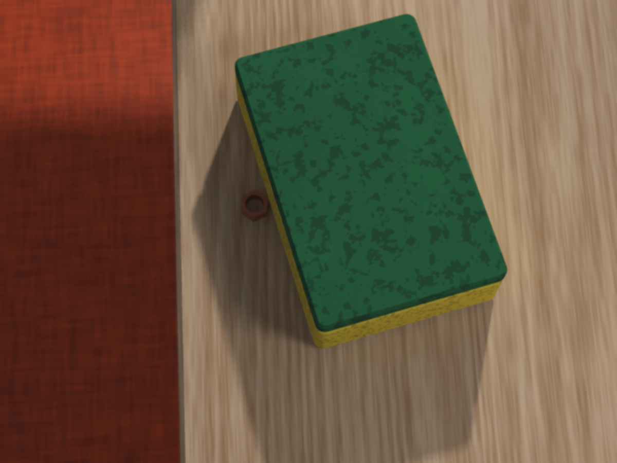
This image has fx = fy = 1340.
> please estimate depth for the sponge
Maybe 46.7 centimetres.
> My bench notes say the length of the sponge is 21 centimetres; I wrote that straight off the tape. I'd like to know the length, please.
21 centimetres end to end.
